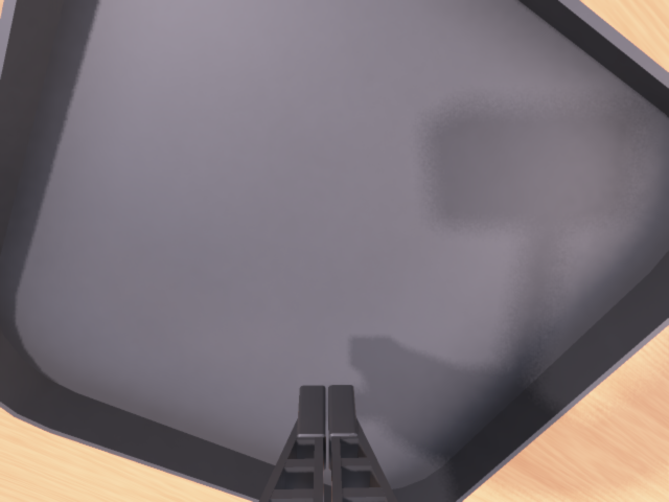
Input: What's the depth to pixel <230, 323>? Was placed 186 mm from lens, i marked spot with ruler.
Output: 186 mm
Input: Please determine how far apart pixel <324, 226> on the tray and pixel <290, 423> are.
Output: 112 mm
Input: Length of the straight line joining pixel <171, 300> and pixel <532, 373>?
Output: 171 mm
